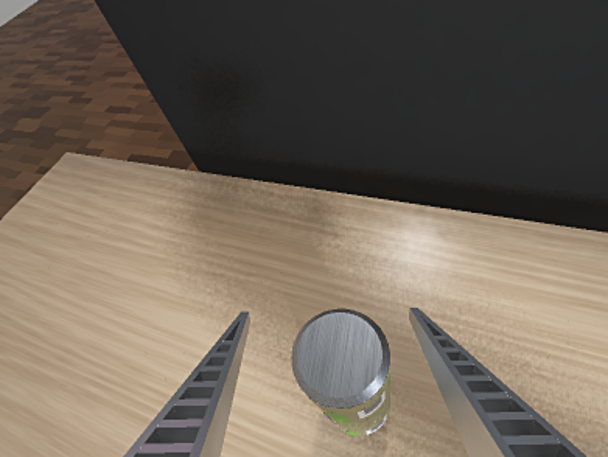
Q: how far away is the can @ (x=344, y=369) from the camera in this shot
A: around 17.2 cm
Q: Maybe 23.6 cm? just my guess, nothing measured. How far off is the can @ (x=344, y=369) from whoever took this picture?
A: around 17.2 cm
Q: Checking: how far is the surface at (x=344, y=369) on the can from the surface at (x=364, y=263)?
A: around 19.7 cm
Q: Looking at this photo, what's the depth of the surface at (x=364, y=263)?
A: around 36 cm
